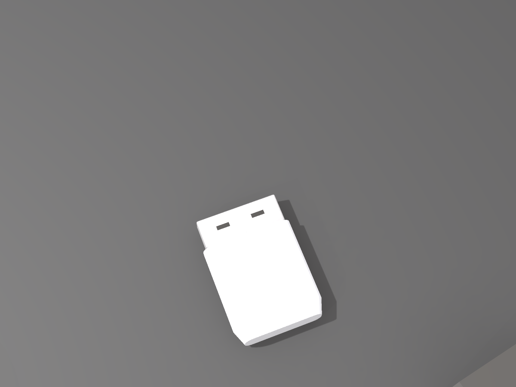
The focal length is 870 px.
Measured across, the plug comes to 3.5 cm.
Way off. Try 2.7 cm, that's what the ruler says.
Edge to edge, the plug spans 2.7 cm.
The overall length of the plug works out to 4 cm.
